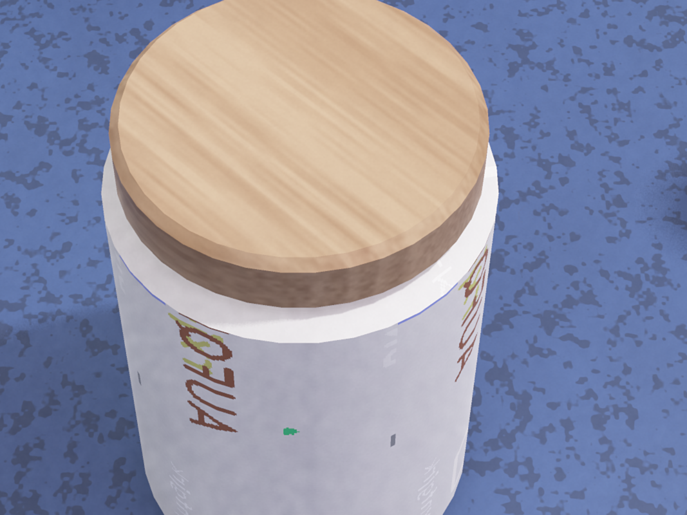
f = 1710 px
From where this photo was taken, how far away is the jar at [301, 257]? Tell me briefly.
Approximately 312 millimetres.
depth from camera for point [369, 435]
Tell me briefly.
About 356 millimetres.
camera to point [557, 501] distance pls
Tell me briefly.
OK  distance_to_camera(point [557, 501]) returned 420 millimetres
That's given as 420 millimetres.
